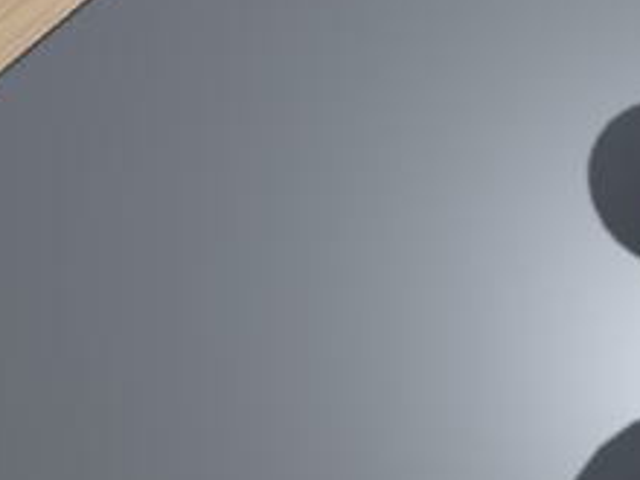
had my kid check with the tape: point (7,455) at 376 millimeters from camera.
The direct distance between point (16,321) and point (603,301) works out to 241 millimeters.
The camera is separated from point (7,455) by 376 millimeters.
